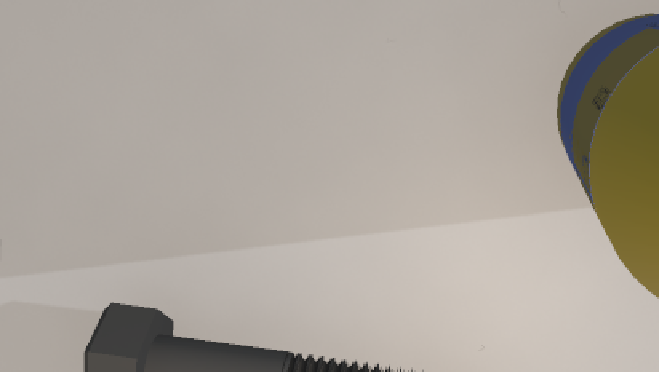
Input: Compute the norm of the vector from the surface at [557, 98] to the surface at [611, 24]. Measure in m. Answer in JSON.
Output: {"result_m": 0.023}
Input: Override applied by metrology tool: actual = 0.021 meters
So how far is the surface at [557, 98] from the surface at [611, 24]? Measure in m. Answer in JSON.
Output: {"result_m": 0.021}
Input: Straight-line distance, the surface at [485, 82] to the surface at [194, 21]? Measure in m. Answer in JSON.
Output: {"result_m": 0.073}
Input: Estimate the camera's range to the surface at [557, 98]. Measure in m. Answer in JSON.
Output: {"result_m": 0.232}
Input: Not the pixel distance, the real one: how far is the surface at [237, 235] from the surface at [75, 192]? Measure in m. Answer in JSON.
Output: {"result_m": 0.044}
